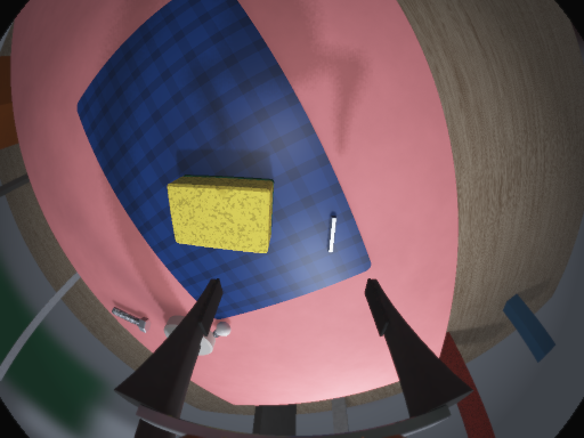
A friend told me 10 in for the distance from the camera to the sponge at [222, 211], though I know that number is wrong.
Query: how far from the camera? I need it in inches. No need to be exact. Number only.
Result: 7
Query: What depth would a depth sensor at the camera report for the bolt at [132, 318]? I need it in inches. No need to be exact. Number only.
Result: 11
